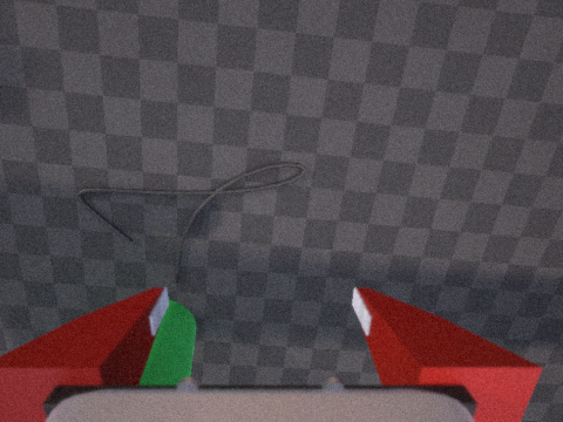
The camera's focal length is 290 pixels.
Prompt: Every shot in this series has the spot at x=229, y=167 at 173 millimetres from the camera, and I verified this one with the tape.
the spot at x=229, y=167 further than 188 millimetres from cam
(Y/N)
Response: N.

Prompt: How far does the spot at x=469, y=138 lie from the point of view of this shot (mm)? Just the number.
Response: 180

